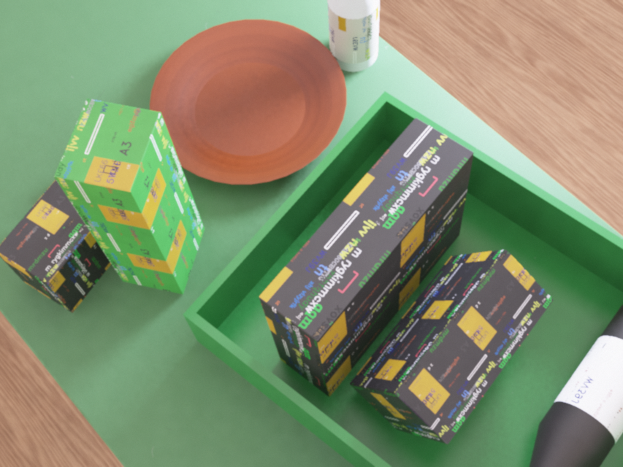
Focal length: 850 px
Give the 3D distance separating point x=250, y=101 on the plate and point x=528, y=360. about 40.5 cm
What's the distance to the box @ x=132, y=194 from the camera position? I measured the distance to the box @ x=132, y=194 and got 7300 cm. About 66 cm, going by the photo. Is 7300 cm a typo?
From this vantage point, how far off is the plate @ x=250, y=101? about 94.2 cm
